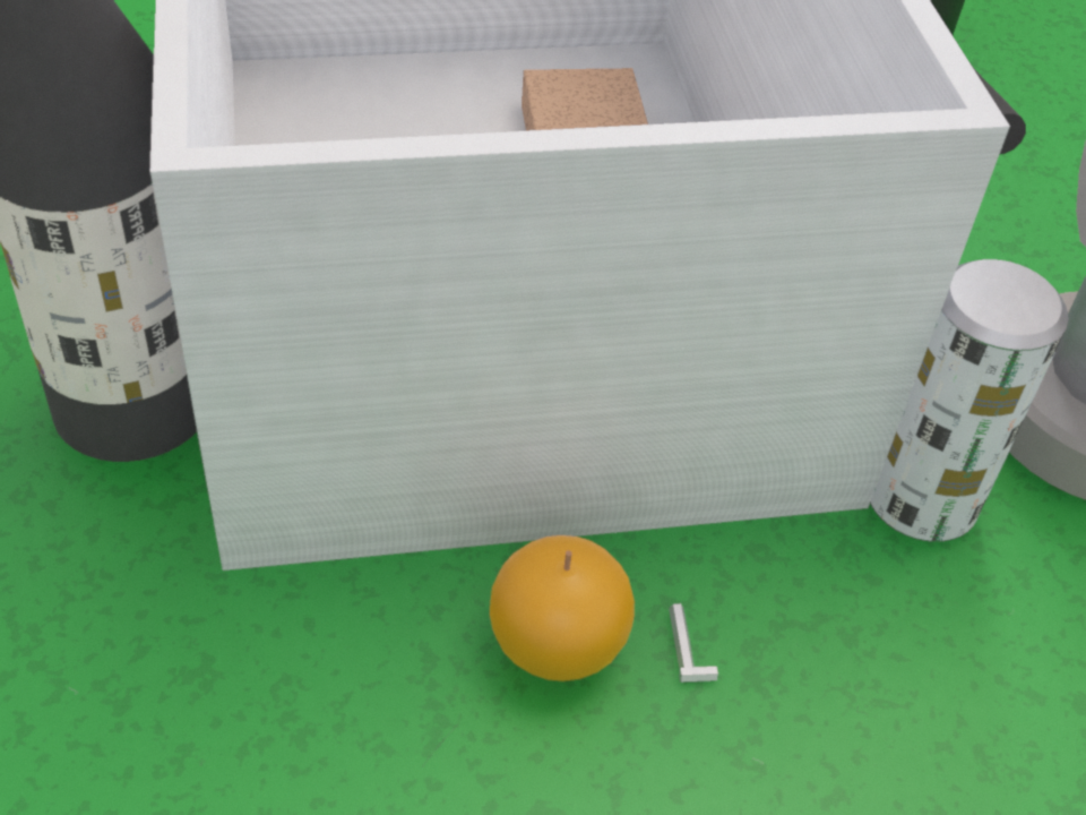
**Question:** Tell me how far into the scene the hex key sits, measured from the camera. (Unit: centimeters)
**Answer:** About 59.8 cm from the camera.

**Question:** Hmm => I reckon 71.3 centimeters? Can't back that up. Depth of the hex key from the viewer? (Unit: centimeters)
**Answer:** It's about 59.8 cm away.

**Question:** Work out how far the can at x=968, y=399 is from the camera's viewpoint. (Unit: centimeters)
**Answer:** Looks like 58 cm.

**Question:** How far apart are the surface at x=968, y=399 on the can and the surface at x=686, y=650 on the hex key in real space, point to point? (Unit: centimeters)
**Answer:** That's roughly 15.8 cm.

